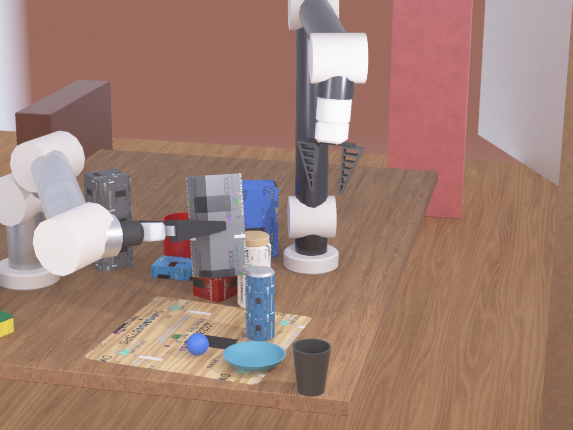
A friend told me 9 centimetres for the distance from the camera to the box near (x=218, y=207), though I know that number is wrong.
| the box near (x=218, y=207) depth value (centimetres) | 228 |
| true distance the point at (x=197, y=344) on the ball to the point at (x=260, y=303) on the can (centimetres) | 14 |
